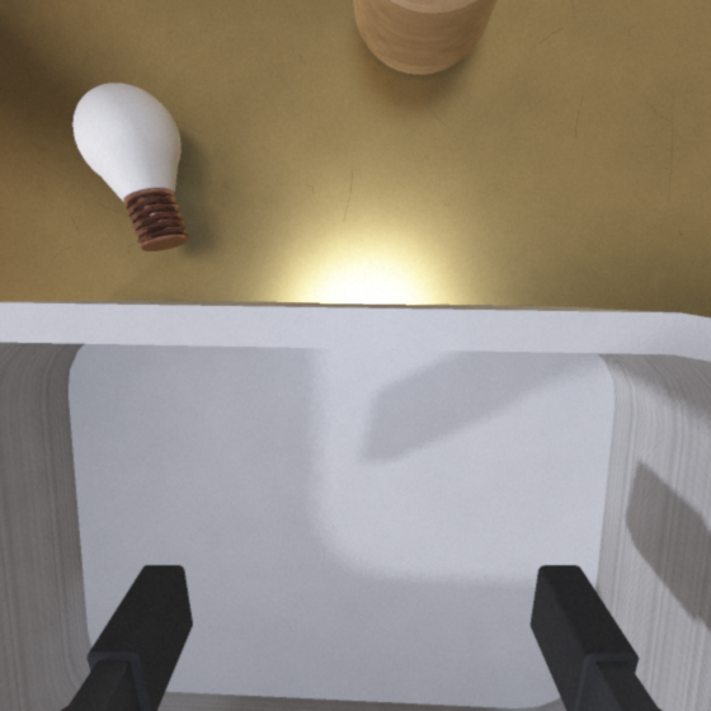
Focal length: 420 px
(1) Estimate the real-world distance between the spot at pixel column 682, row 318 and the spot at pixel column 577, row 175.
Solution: About 7.2 centimetres.
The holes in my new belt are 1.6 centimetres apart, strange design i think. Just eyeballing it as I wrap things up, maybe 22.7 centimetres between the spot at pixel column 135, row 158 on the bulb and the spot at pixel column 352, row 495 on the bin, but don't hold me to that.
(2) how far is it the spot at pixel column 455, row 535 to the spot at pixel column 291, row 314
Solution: About 10.5 centimetres.
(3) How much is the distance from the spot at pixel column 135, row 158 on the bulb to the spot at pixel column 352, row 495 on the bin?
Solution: About 11.9 centimetres.
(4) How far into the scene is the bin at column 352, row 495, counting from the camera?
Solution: About 14.2 centimetres.
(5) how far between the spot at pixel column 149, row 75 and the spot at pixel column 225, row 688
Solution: About 21 centimetres.
